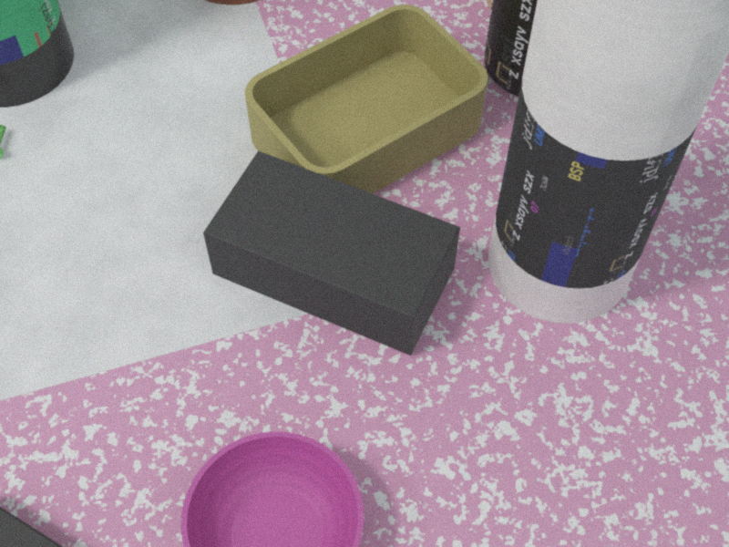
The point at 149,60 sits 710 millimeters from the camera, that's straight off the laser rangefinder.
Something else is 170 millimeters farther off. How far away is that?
880 millimeters
